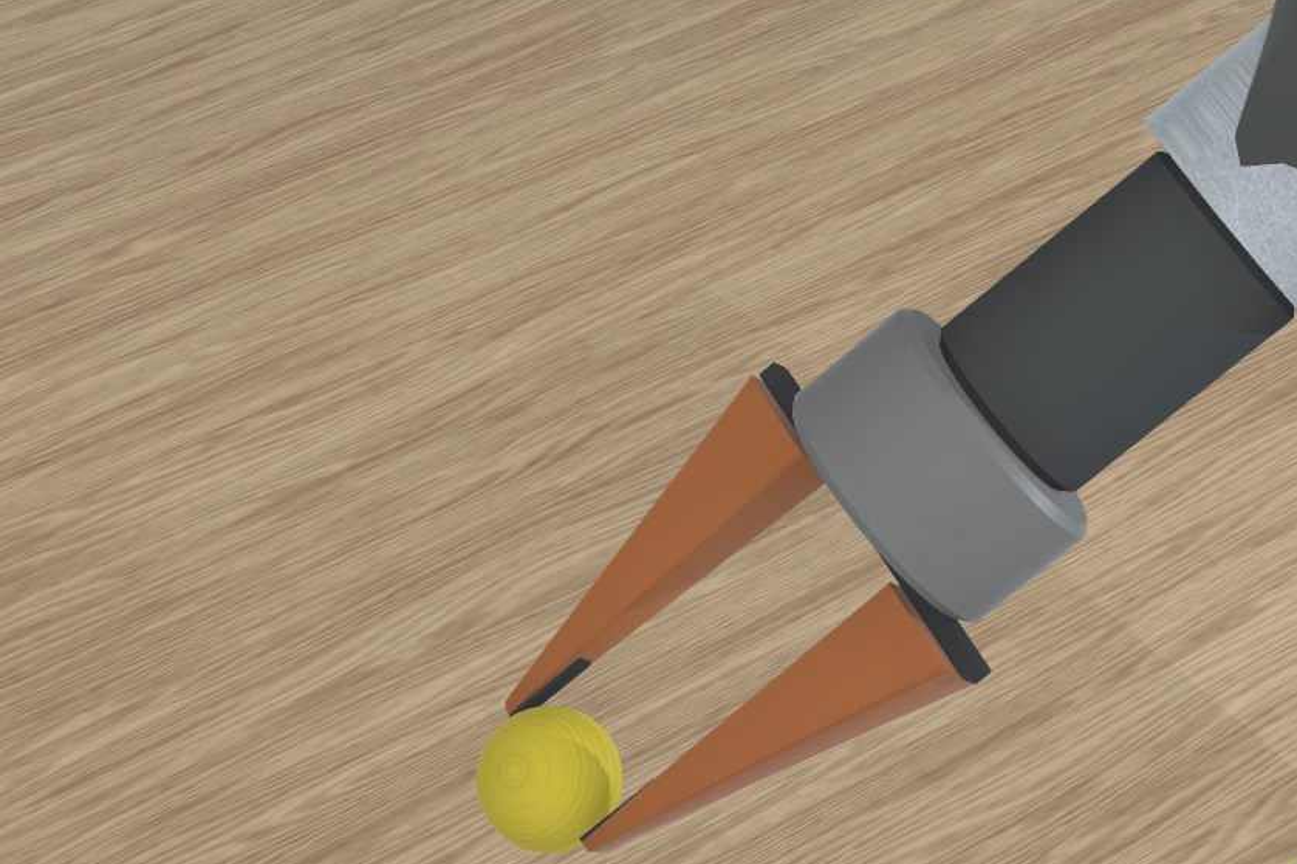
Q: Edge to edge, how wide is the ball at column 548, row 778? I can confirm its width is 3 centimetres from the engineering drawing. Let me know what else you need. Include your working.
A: Actual size ≈ 3.0 cm (given)
So the width is 3.0 cm.
